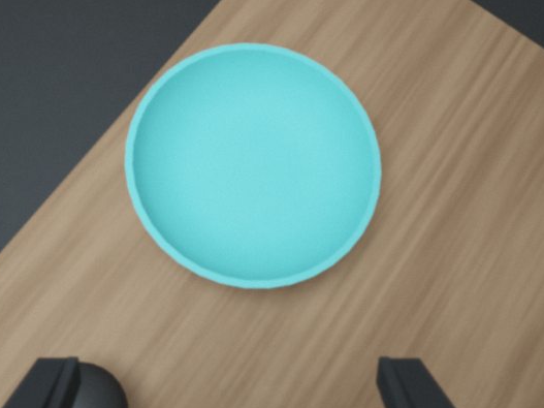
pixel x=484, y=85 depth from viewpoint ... 303 millimetres.
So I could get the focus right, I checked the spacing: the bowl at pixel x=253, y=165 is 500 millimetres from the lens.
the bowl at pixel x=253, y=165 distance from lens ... 500 millimetres.
